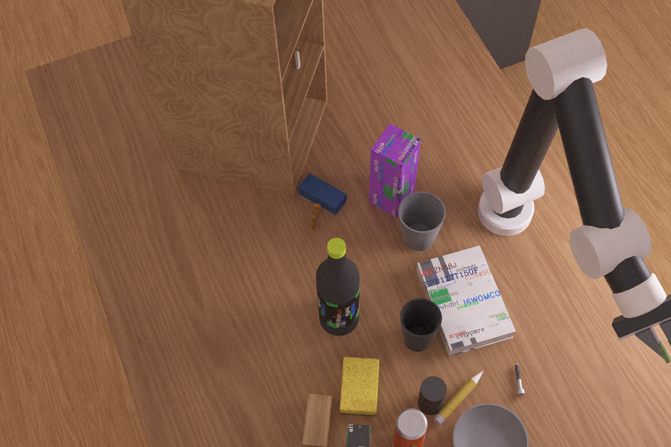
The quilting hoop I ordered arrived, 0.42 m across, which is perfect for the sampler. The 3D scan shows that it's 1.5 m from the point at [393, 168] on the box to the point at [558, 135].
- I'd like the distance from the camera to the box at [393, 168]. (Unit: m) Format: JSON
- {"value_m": 2.11}
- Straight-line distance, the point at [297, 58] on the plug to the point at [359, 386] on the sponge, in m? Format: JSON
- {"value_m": 0.8}
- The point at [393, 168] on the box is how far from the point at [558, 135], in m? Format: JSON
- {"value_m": 1.5}
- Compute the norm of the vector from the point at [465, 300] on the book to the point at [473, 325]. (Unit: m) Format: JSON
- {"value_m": 0.06}
